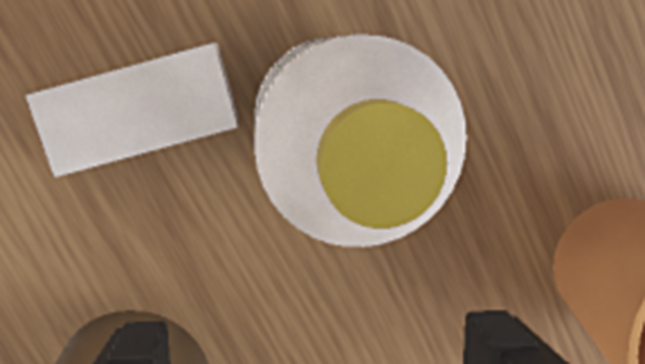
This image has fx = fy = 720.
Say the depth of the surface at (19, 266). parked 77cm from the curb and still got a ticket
Its depth is about 29.6cm.
